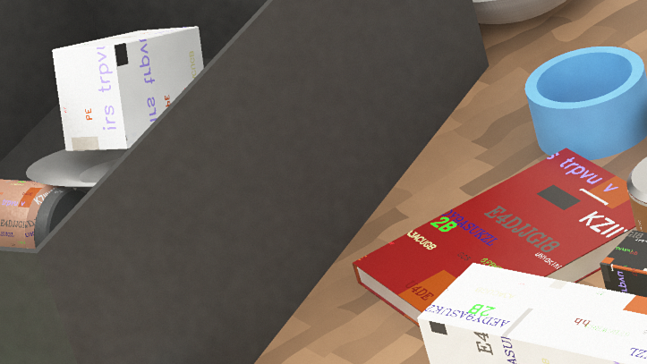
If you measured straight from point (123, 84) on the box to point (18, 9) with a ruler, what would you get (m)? 0.24m.
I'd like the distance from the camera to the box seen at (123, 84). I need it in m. 2.09m.
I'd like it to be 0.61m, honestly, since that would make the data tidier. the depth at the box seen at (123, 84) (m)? 2.09m.
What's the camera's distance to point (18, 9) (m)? 2.29m.
